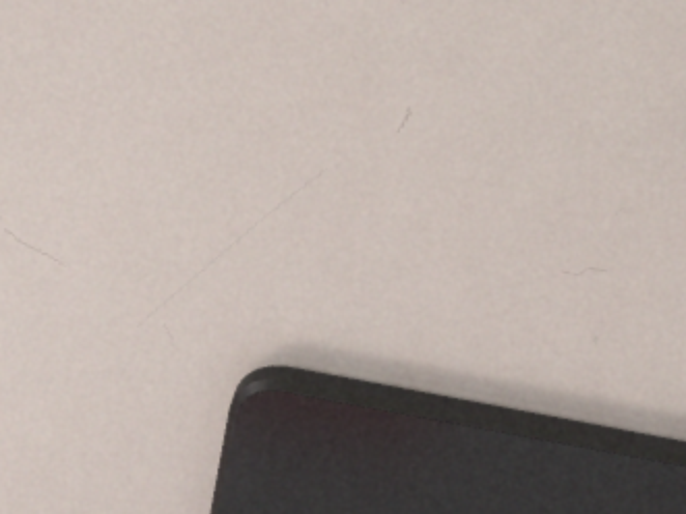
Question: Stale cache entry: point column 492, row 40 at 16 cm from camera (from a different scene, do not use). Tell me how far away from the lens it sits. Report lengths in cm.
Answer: approximately 15.1cm

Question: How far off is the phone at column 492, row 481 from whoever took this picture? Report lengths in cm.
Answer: approximately 18.9cm

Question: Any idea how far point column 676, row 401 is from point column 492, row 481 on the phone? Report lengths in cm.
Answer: approximately 4.7cm

